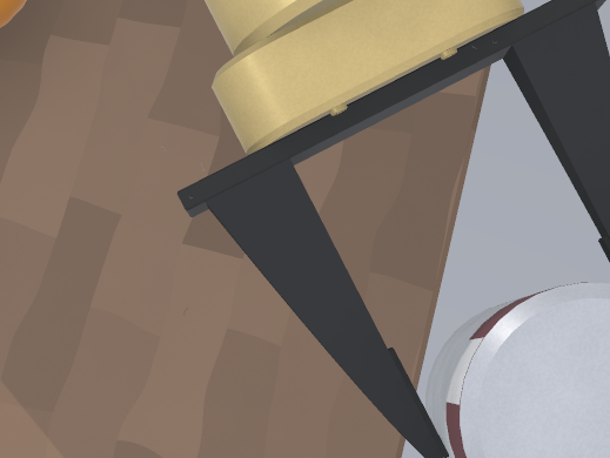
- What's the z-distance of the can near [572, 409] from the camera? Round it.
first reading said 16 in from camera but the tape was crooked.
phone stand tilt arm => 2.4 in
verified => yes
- It's 17 in away.
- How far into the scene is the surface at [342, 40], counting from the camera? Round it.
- It's about 18 in away.
